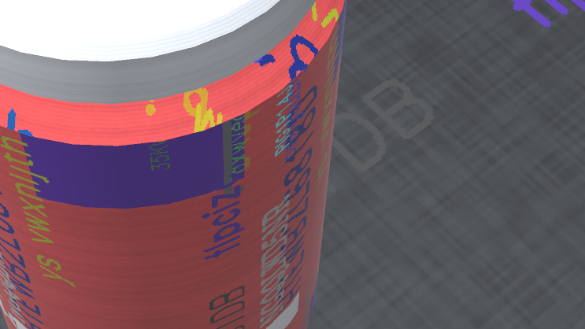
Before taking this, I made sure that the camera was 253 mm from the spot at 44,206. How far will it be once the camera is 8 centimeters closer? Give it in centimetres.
17.3 centimeters
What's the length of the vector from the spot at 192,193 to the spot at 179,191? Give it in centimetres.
approx. 0.3 centimeters
